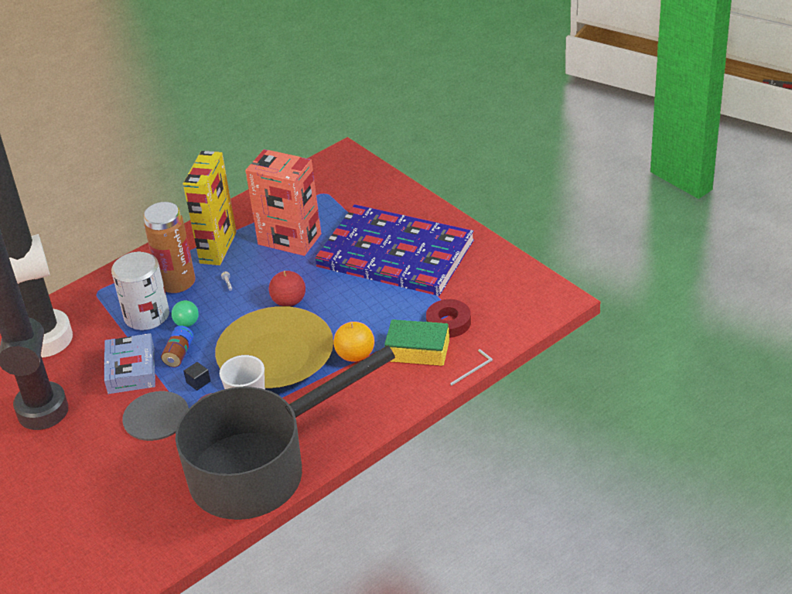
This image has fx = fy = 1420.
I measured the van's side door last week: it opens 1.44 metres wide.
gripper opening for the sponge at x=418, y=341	0.07 metres
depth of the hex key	2.16 metres
